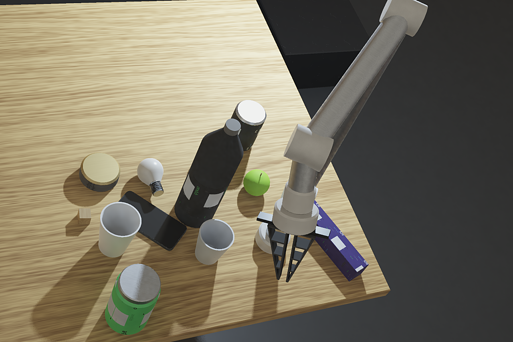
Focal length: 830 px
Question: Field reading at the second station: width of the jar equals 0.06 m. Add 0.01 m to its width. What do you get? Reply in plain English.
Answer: Going by the figure you gave, it's 0.07 m.

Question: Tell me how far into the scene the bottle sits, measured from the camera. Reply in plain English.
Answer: Seen from the camera, the bottle lies at a depth of 1.2 m.

